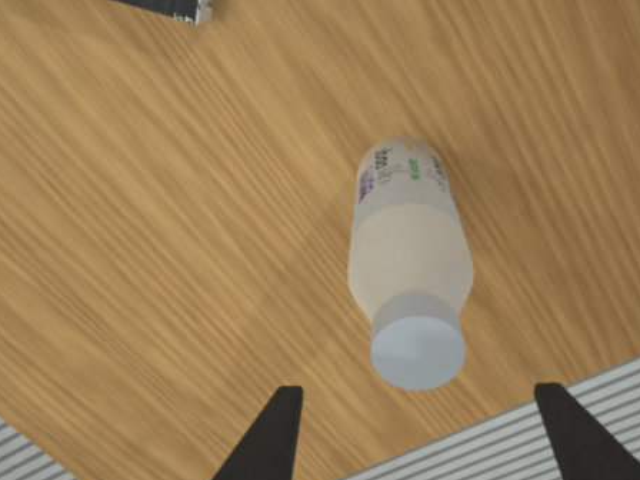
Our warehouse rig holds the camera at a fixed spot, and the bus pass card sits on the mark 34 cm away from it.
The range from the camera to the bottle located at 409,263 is 18.3 cm.
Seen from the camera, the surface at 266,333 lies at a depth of 36.2 cm.
